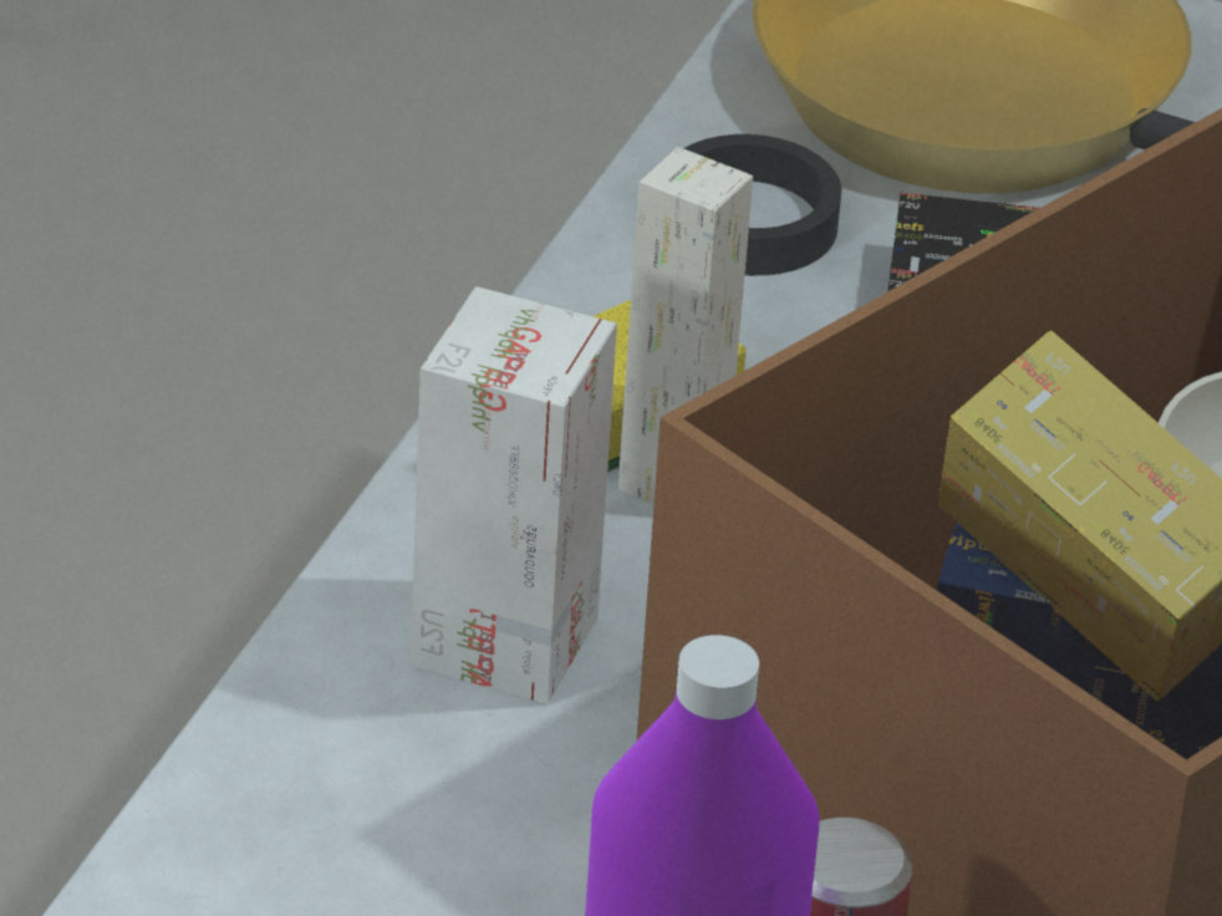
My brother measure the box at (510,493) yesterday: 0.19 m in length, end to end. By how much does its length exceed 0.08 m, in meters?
0.11 m
